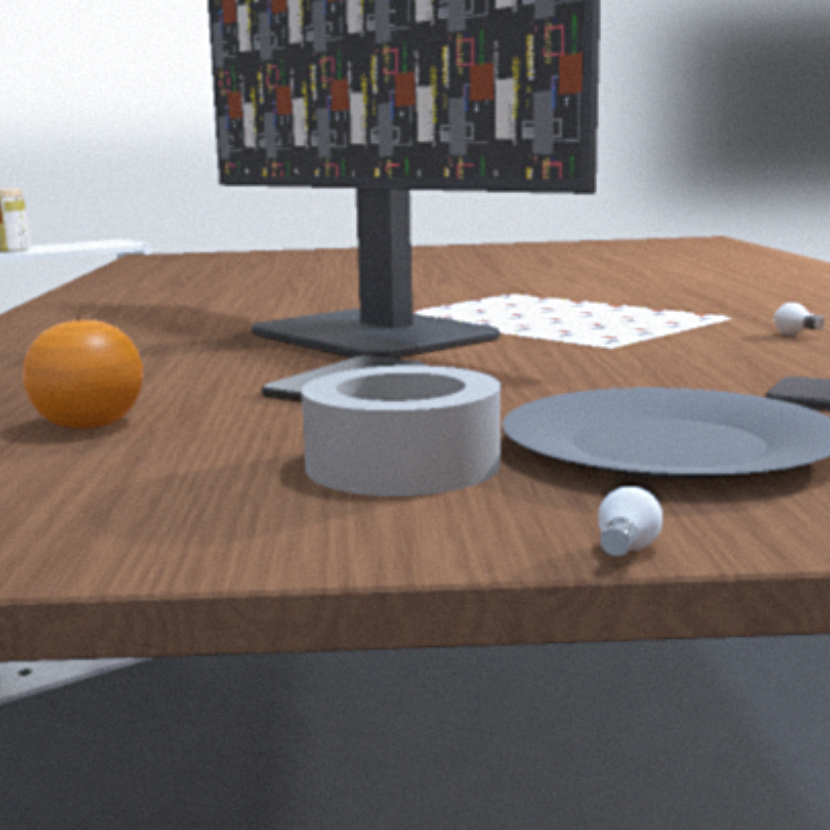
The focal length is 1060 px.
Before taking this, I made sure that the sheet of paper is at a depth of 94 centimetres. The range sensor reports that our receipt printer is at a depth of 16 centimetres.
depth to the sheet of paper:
94 centimetres.
